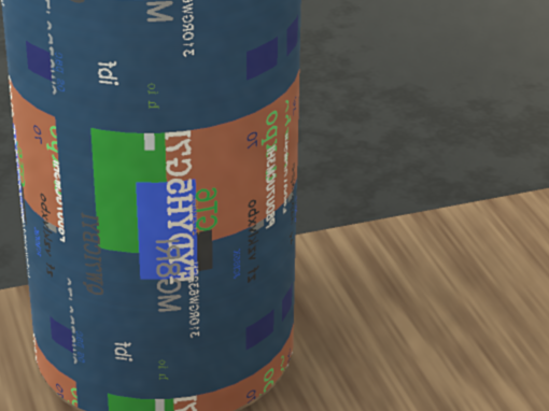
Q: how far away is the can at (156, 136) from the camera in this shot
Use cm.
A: 31.1
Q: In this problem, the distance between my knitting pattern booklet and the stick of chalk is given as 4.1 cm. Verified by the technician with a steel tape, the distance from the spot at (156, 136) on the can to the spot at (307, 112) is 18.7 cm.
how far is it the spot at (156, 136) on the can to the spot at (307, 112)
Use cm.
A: 18.7
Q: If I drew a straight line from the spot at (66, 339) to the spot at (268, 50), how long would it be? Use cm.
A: 8.8
